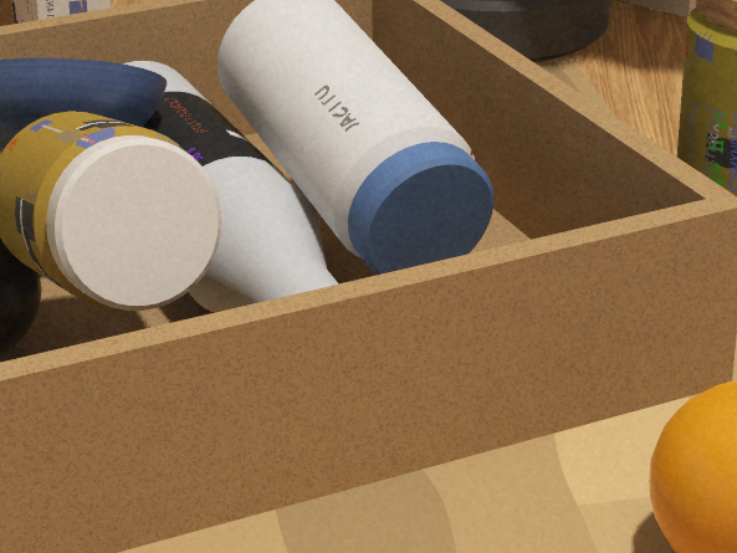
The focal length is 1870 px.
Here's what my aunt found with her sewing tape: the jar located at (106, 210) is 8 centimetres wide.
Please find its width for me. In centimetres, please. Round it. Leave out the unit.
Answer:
8
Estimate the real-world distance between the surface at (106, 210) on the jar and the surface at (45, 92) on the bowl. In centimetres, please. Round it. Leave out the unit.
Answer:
15
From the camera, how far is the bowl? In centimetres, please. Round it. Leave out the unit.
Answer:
93
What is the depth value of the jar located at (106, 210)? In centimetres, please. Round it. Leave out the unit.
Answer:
80
